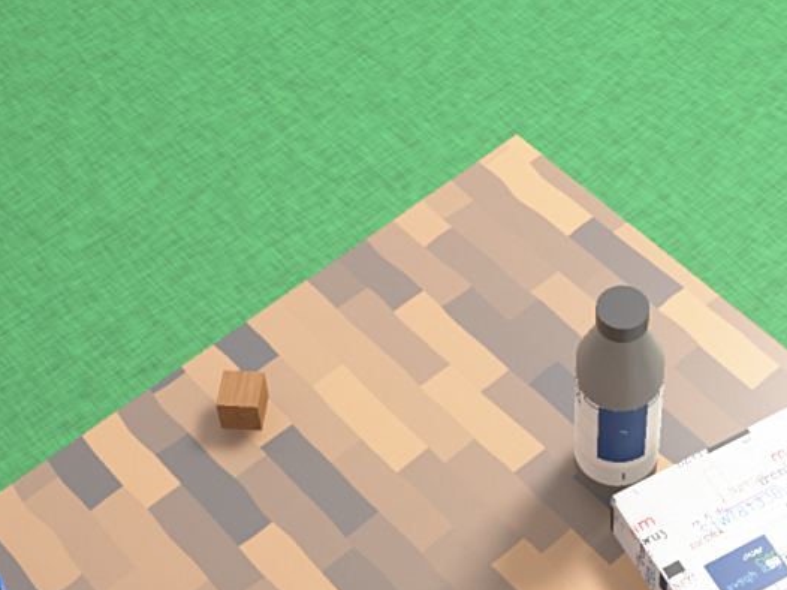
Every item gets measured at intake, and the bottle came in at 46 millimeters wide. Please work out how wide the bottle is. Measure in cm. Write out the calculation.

Actual size: about 4.6 cm (from the question)
There's nothing to calculate: the width is 4.6 cm.
